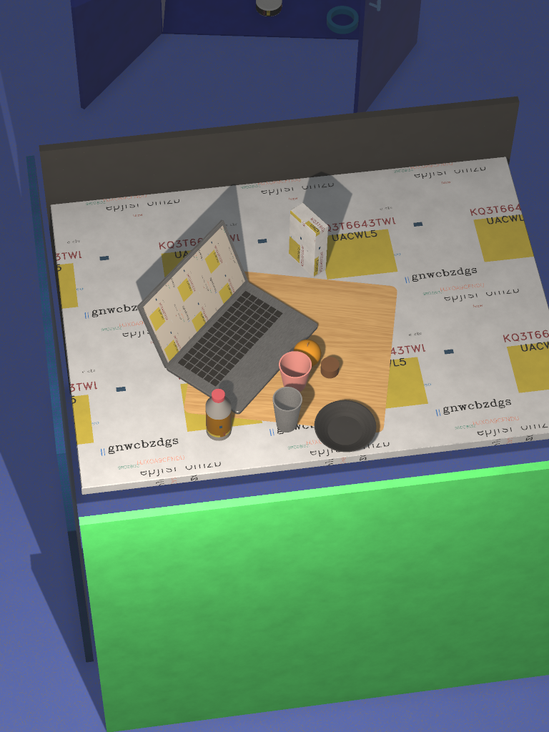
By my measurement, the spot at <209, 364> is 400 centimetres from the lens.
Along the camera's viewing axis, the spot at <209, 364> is 400 centimetres out.
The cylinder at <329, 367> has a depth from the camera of 398 centimetres.
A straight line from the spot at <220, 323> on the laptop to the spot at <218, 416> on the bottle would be 29 centimetres long.
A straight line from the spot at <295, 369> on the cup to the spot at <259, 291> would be 21 centimetres long.
